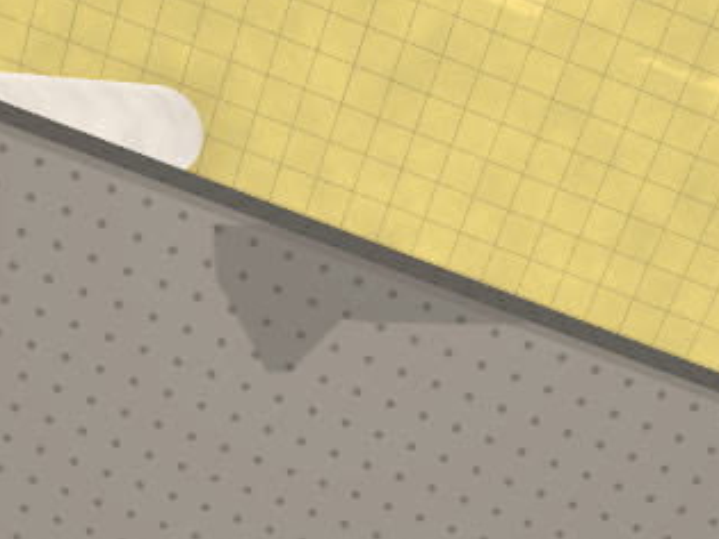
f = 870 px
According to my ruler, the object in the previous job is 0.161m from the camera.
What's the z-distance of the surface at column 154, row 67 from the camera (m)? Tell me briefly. I'd say 0.899m.
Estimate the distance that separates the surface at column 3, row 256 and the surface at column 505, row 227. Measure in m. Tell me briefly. ~0.71m
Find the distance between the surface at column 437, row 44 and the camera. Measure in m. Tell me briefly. I'd say 0.859m.
